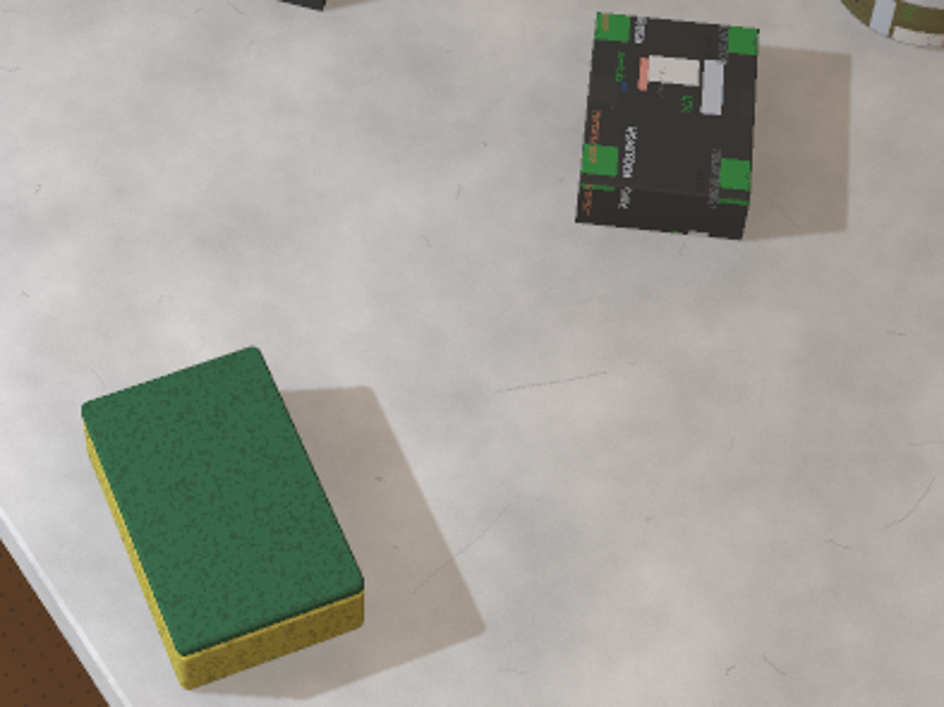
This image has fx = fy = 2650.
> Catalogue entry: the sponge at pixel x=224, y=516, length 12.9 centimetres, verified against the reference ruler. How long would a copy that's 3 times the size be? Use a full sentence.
It works out to 38.7 centimetres.
